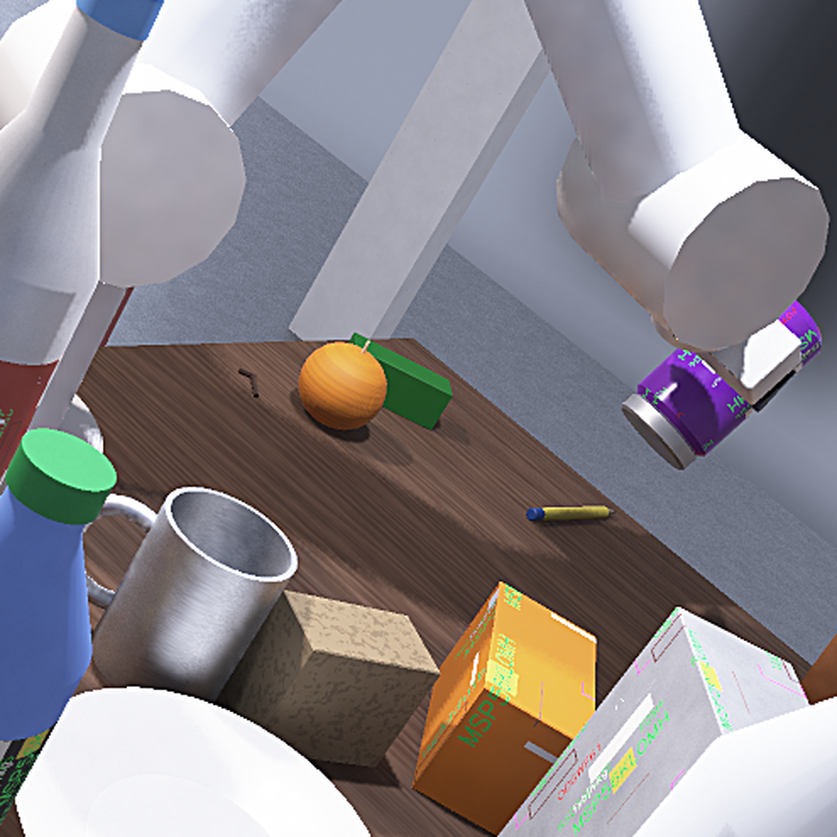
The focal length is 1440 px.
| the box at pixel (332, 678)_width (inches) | 4 |
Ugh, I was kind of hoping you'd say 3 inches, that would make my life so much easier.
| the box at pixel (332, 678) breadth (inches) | 4 |
